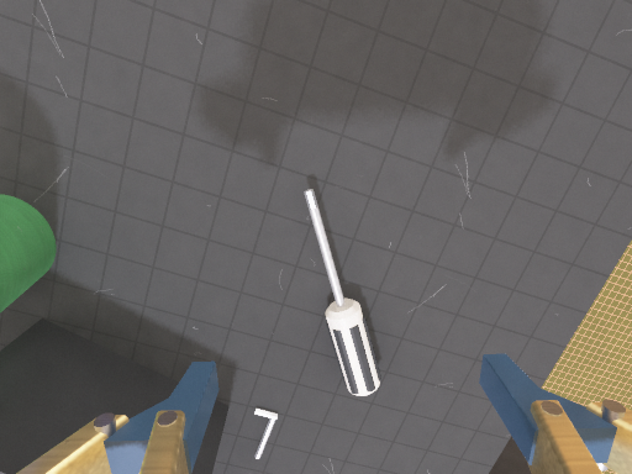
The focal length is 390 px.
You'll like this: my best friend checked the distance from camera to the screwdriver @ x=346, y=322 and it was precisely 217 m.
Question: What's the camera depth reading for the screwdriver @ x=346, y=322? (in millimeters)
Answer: 217 m can't be right. It looks like about 217 mm.

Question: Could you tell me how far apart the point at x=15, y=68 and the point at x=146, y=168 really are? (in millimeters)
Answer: Around 76 mm

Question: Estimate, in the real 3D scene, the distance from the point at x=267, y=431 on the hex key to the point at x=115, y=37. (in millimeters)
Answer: Around 249 mm

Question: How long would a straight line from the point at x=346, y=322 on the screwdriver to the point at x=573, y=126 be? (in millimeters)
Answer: Around 164 mm

